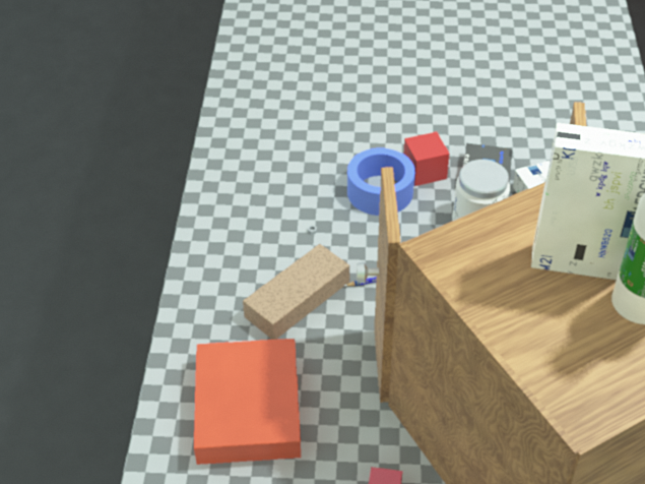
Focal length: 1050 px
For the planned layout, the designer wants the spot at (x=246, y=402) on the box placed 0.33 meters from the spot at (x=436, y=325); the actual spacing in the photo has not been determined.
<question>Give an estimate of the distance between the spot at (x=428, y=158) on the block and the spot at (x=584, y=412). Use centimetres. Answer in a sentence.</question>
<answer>Measured point to point, the spot at (x=428, y=158) on the block and the spot at (x=584, y=412) are 70.2 cm apart.</answer>
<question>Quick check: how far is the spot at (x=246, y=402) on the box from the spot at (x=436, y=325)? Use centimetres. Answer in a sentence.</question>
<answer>The distance from the spot at (x=246, y=402) on the box to the spot at (x=436, y=325) is 31.7 cm.</answer>
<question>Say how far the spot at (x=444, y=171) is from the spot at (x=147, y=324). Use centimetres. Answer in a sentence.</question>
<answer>The segment joining the spot at (x=444, y=171) and the spot at (x=147, y=324) has a length of 94.9 cm.</answer>
